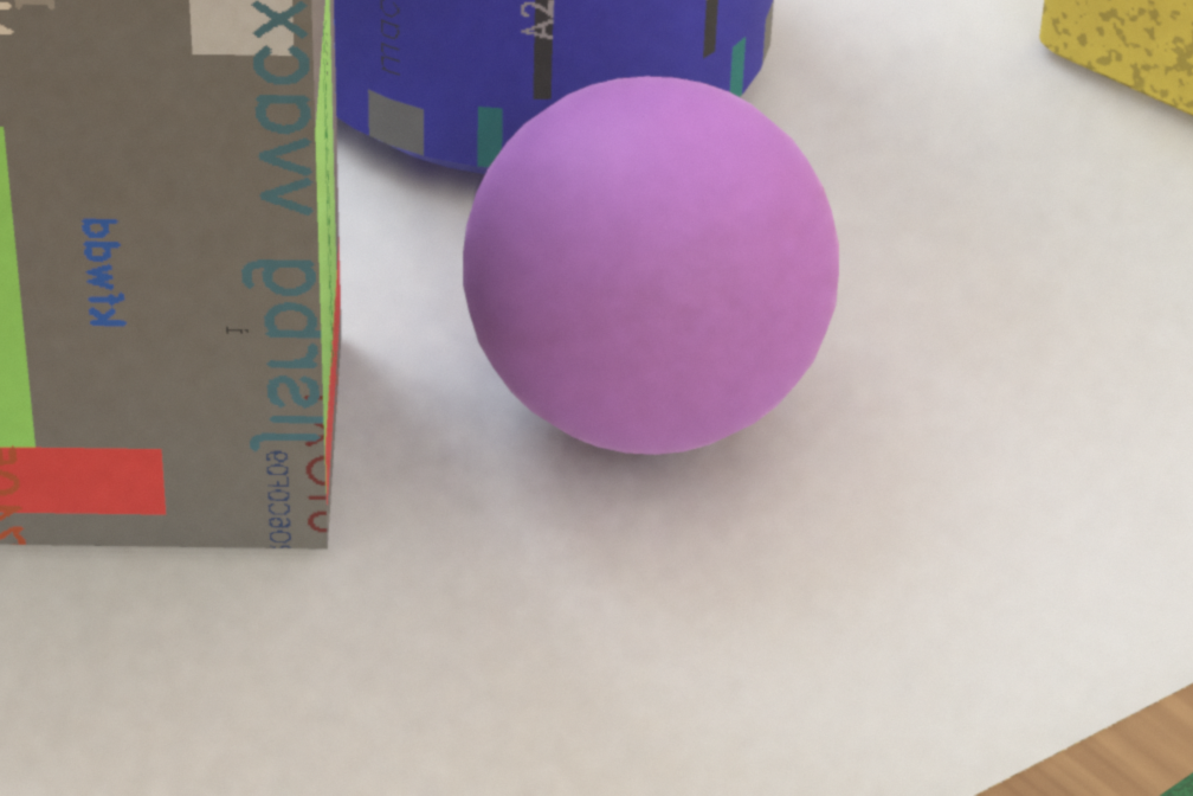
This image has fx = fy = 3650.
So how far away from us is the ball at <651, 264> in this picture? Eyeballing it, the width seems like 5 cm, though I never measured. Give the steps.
Actual span ≈ 4.4 cm
Opposite edges: (463, 265), (838, 265)
Apparent span = 838 − 463 = 375 px
Distance = focal length × actual span / apparent span = 3650 × 4.4 / 375 = 42.8 cm
